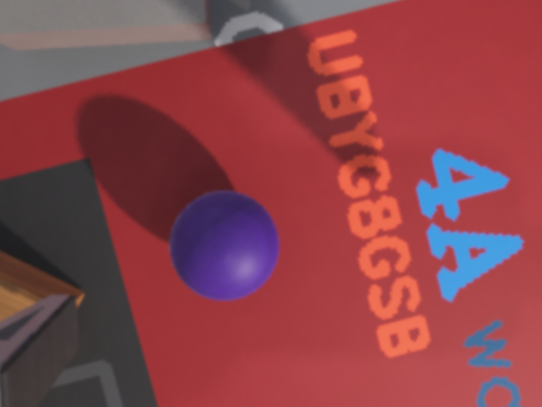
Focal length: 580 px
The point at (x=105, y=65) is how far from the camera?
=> 14.6 centimeters
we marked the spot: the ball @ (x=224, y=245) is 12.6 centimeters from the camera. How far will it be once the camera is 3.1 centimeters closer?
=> 9.5 centimeters
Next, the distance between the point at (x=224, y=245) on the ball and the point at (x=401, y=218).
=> 5.3 centimeters
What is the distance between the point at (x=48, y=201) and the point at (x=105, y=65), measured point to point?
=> 3.8 centimeters
